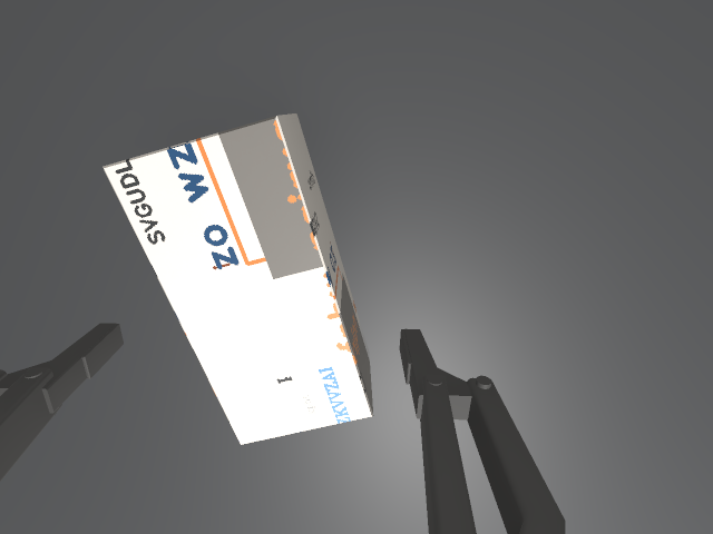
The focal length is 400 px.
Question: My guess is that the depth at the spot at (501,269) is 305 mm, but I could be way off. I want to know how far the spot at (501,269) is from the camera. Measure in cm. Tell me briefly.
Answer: Somewhere near 23.7 centimetres.

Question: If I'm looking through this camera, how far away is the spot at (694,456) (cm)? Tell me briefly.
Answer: The depth is 29.4 centimetres.

